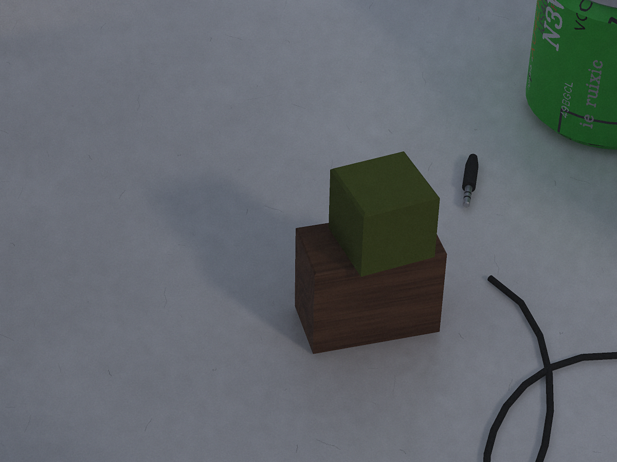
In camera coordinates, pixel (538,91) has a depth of 77 cm.
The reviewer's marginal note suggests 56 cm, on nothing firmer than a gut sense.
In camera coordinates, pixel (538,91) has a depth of 77 cm.
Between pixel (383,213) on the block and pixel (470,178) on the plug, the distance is 14 cm.
